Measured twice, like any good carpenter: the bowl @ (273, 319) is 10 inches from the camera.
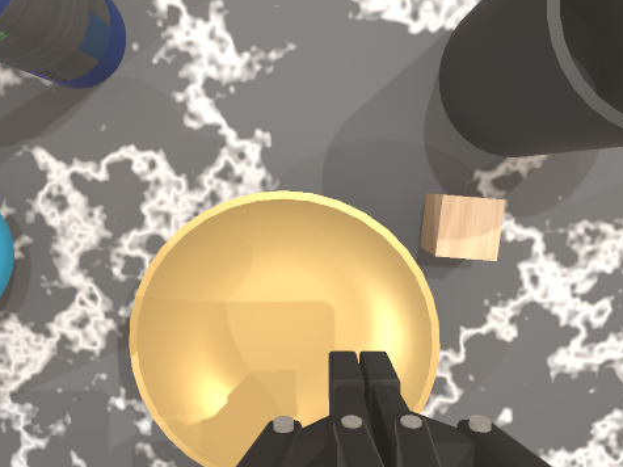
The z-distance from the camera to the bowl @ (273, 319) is 10 inches.
